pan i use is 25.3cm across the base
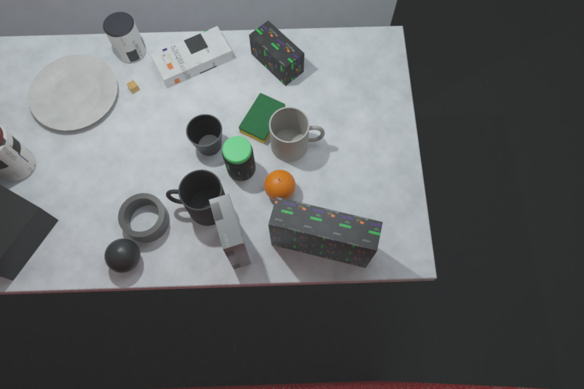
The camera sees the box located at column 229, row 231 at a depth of 91.7cm.
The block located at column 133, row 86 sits 121.2cm from the camera.
